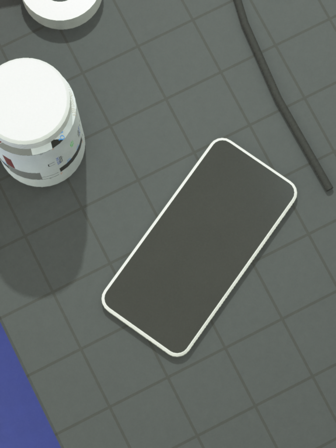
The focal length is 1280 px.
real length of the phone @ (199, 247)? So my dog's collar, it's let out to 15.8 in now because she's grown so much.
5.9 in

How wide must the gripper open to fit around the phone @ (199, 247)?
2.9 in

